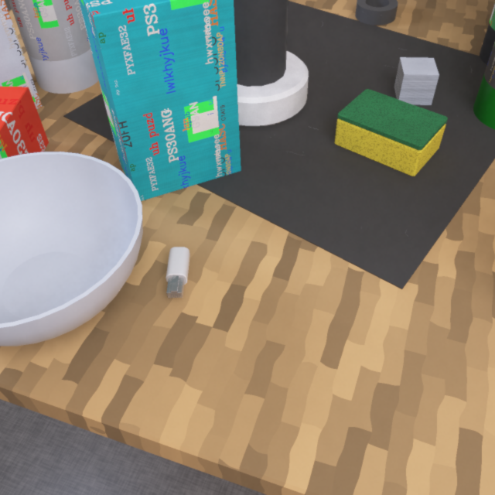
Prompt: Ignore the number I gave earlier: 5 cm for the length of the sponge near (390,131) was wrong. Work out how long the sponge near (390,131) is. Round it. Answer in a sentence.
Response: That's around 10 cm.

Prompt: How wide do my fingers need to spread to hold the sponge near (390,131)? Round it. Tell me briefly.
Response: Just about 7 cm.

